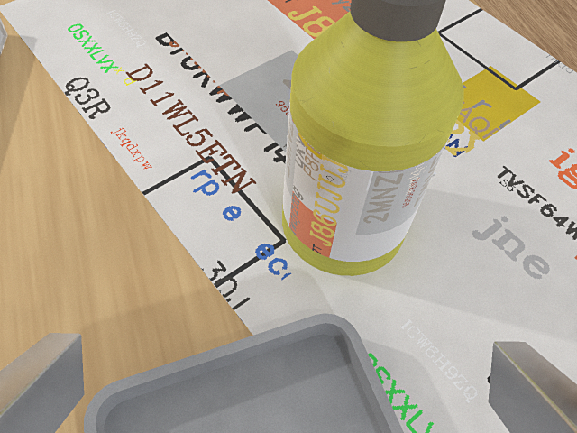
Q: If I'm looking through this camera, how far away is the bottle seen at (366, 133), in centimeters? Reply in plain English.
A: Its depth is about 18.6 cm.
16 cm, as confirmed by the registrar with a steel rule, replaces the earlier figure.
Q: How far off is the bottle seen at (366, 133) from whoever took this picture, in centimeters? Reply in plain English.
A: 16 cm from the camera.
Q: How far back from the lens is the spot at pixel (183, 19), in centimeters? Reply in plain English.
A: The camera is 32.1 cm from the spot at pixel (183, 19).
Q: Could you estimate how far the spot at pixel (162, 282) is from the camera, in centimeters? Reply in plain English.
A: The camera is 22.6 cm from the spot at pixel (162, 282).
